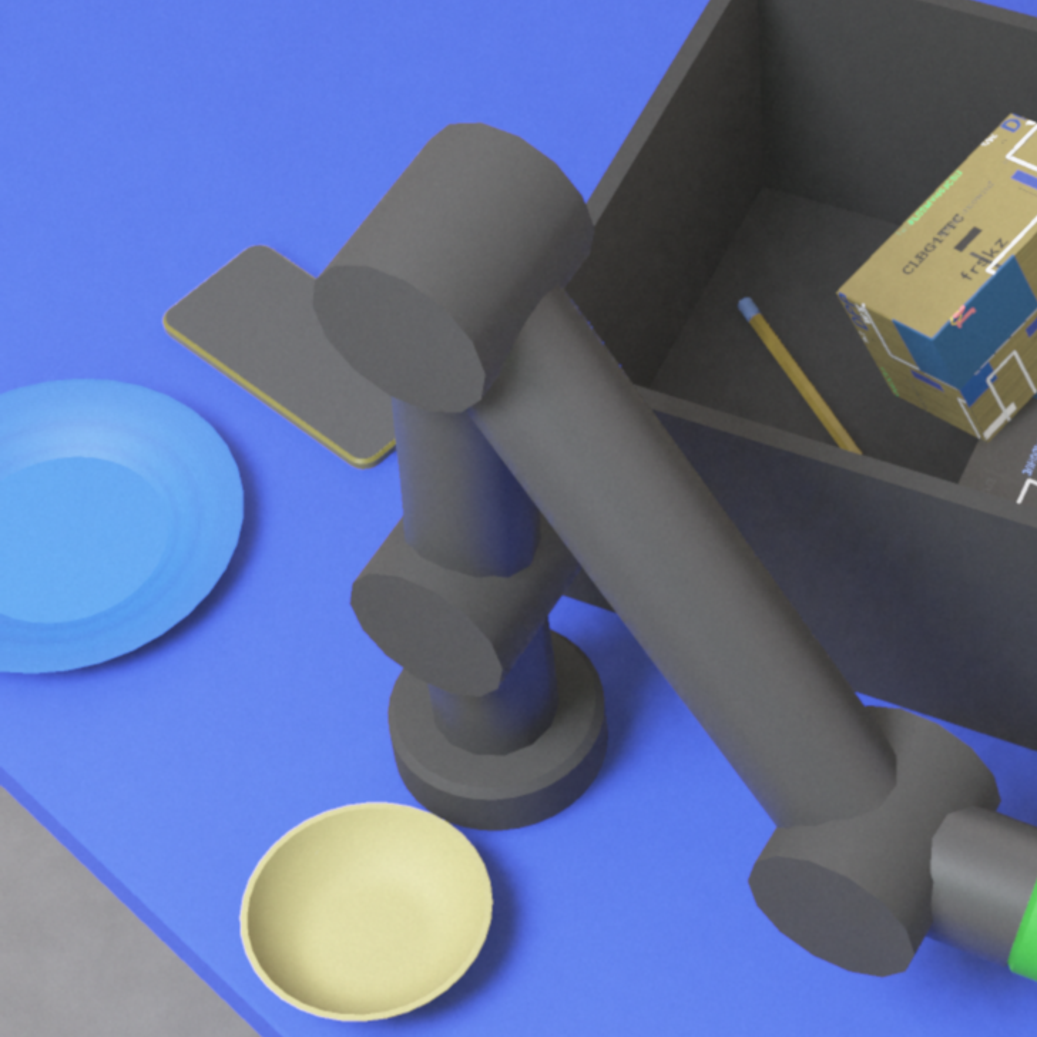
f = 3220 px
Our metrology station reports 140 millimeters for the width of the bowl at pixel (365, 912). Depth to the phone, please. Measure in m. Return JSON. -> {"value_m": 2.09}
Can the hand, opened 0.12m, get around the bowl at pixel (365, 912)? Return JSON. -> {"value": false}
